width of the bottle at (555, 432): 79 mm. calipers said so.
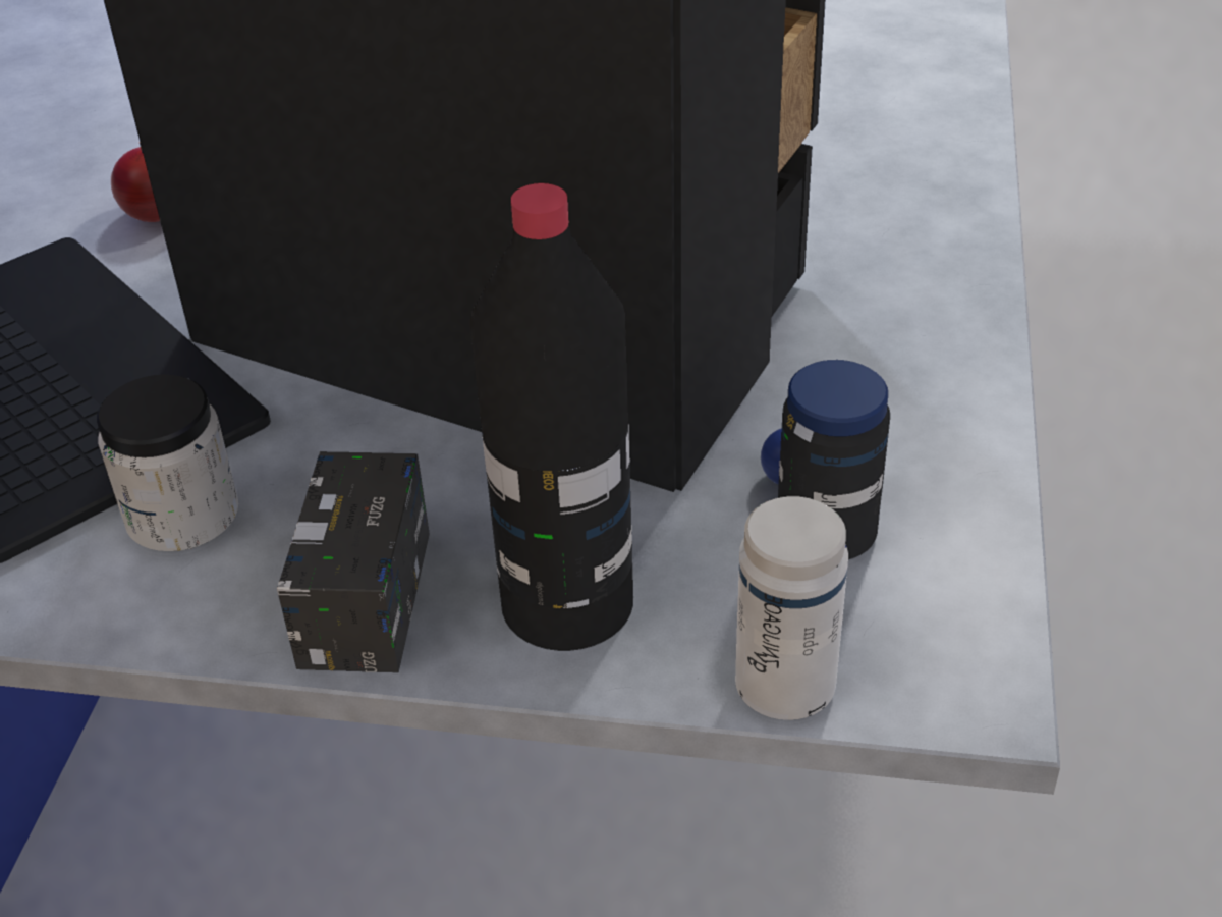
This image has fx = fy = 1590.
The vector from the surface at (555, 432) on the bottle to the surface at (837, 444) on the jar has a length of 186 mm.
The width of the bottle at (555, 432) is 79 mm.
